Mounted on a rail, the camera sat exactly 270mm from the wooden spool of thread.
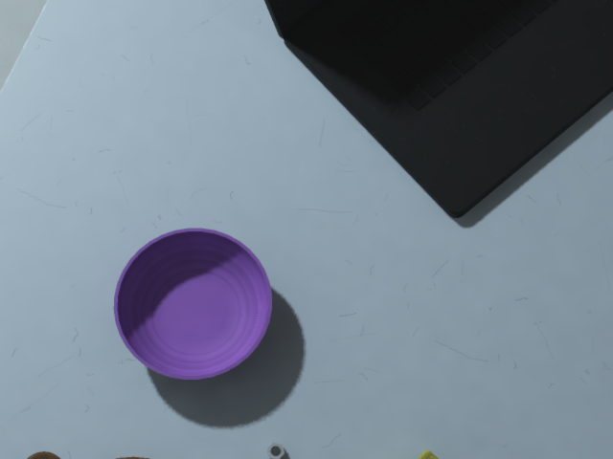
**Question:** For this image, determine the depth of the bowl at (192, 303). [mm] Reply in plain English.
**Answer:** About 1078mm.

